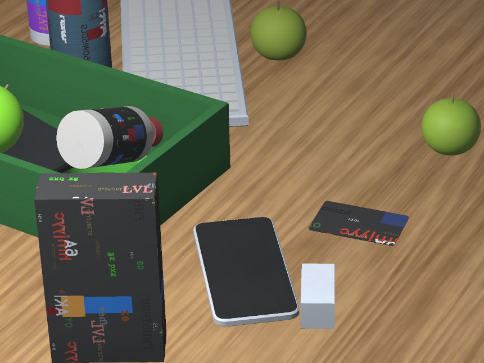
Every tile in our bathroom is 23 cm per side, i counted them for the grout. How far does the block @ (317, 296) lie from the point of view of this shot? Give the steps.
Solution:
Actual span ≈ 2.9 cm
Edge pixels: (301, 296), (334, 296)
Span in pixels = 334 − 301 = 33 px
Focal length ≈ 1660 px
Distance = focal length × actual span / span in pixels = 1660 × 2.9 / 33 = 145.9 cm
